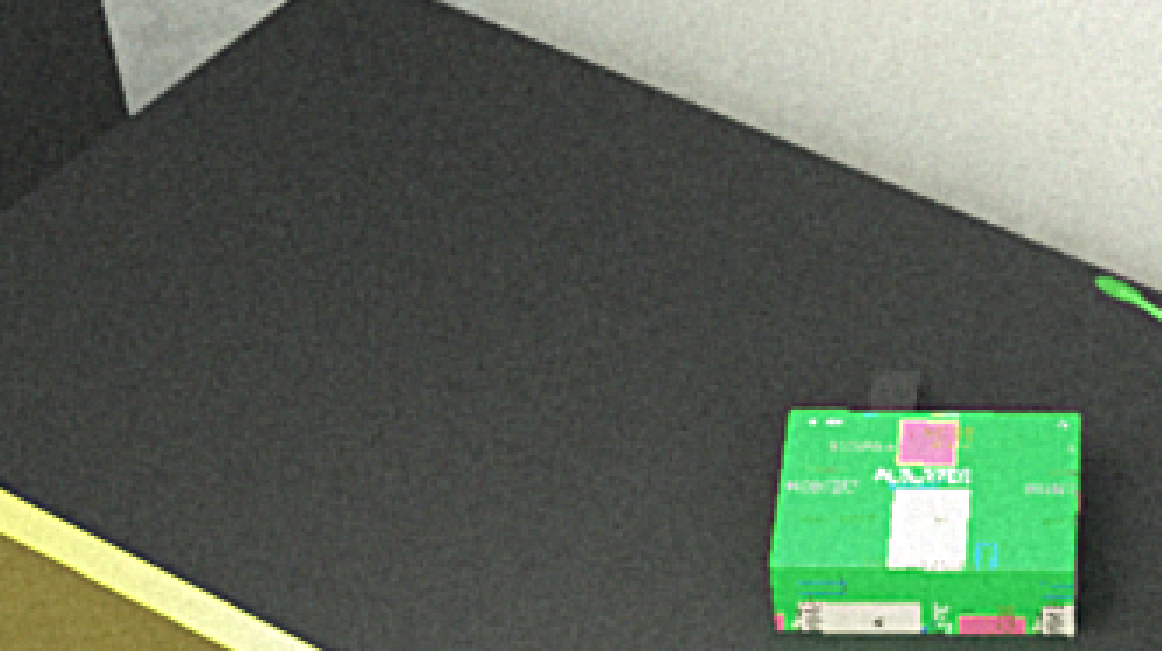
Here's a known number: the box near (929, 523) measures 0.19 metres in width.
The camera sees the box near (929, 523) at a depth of 2.32 metres.
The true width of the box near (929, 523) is 0.19 metres.
